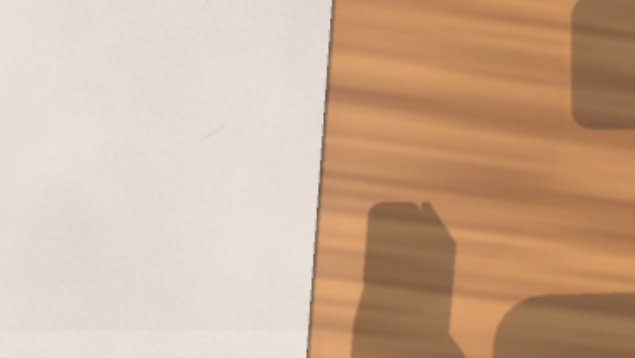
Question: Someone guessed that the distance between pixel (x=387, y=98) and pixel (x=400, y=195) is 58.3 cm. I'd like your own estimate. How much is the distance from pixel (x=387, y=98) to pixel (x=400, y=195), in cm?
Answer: 1.9 cm

